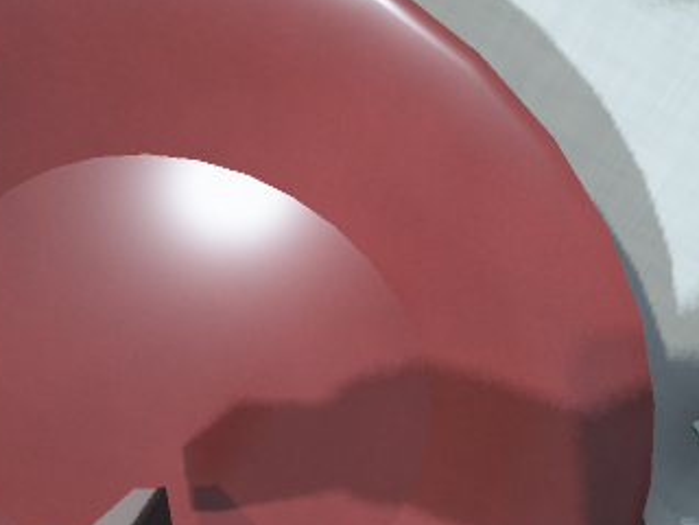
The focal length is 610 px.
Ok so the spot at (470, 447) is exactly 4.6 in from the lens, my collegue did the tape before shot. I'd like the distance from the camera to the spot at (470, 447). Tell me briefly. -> In camera coordinates, the spot at (470, 447) has a depth of 4.6 in.
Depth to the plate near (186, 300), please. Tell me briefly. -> Relative to the camera, the plate near (186, 300) sits at a depth of 4.8 in.
